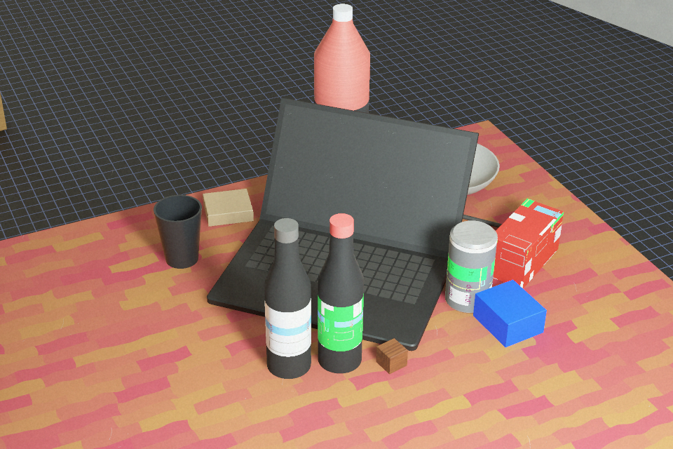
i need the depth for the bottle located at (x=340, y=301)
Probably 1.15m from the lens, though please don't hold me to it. Its depth is about 1.48m.
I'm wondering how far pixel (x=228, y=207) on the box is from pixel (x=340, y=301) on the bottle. roughly 0.41m
